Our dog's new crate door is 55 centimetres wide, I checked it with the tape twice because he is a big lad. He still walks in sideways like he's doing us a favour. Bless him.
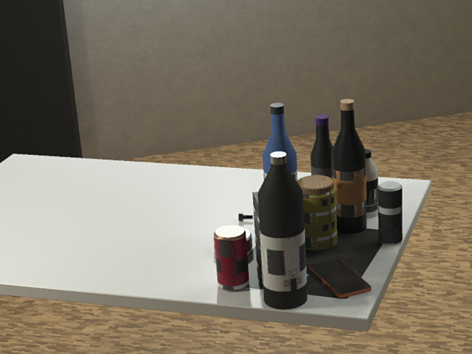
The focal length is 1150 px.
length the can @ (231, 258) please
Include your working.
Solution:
Depth ≈ 235.0 cm
Opposite edges: (229, 225), (233, 290)
Size in the image = √((233 - 229)² + (290 - 225)²) = 65 px
Physical size = depth · size in the image / focal length = 235.0 · 65 / 1150 = 13.3 cm
